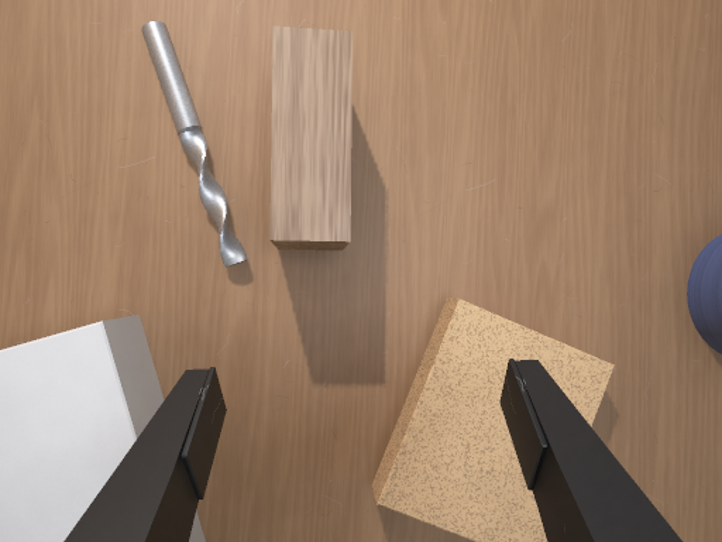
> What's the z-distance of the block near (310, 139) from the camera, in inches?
7.6 inches.
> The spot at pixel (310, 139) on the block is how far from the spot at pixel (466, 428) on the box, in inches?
5.8 inches.
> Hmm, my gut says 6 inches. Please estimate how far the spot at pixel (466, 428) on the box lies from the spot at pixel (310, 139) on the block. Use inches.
5.8 inches.
